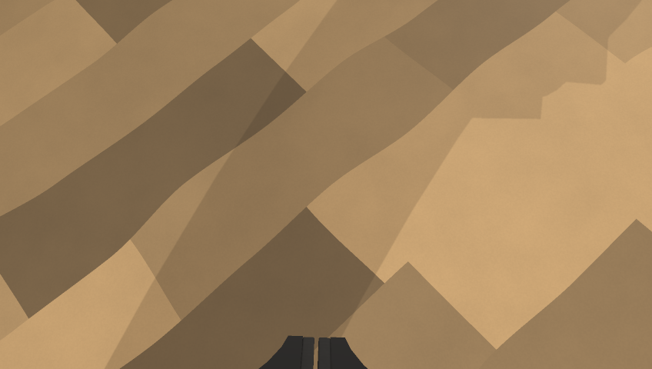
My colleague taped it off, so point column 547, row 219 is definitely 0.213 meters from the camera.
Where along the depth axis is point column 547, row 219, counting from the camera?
0.213 meters
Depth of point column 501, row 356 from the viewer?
0.194 meters
